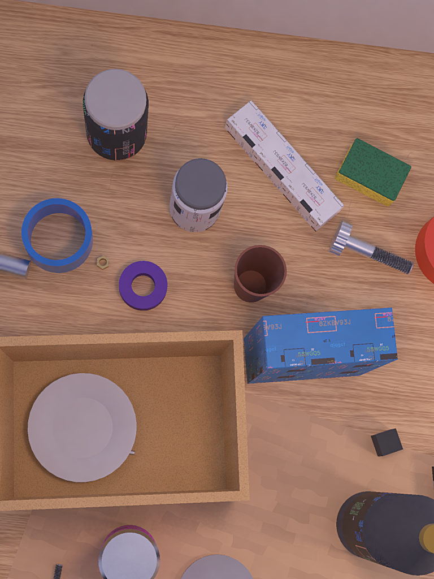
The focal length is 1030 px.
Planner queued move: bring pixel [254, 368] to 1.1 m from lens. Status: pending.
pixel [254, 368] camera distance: 1.31 m.
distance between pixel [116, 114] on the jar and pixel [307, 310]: 0.37 m.
